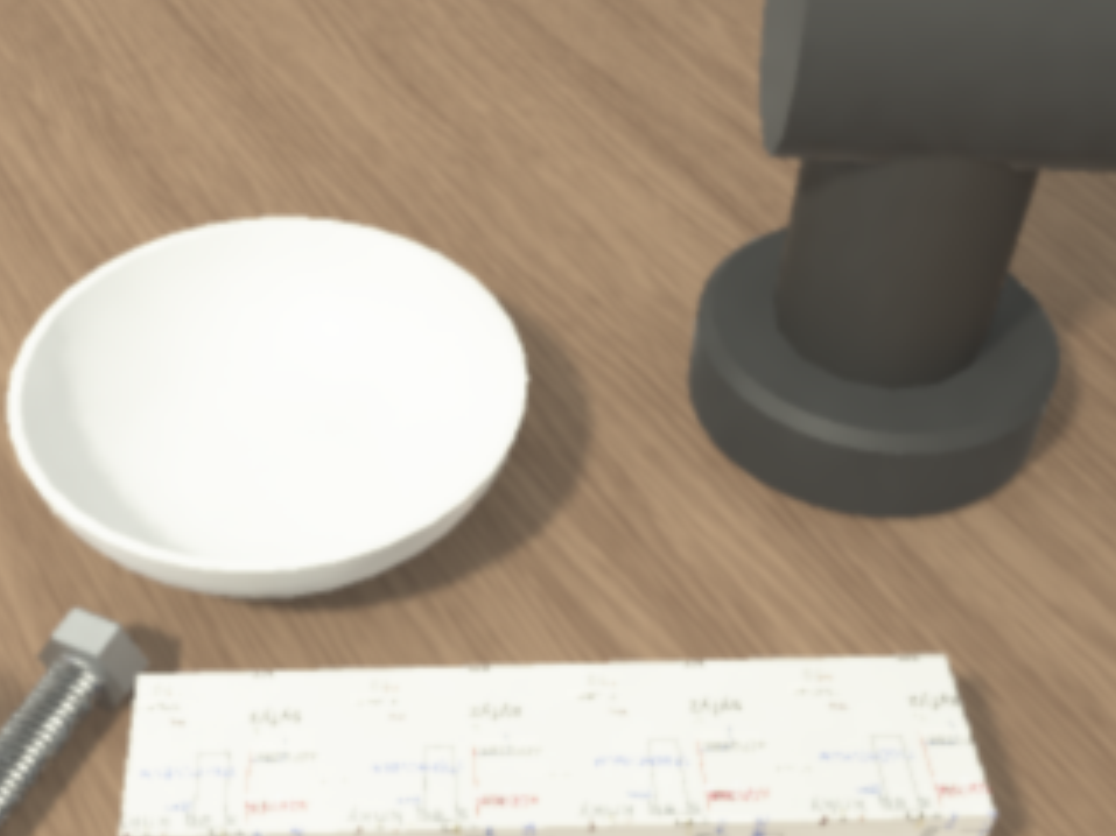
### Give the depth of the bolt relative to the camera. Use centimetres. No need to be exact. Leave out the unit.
41

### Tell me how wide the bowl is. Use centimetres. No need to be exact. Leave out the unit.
15

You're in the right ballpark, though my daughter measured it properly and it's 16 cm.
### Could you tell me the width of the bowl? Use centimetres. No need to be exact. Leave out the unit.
16

